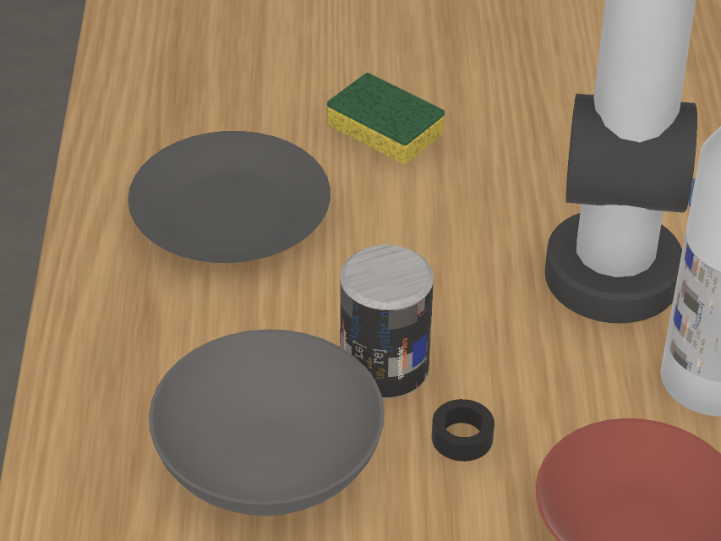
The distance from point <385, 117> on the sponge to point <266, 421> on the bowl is 38 centimetres.
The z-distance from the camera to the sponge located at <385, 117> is 167 centimetres.
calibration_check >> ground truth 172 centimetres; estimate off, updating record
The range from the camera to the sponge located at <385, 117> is 172 centimetres.
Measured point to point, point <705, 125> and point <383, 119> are 33 centimetres apart.
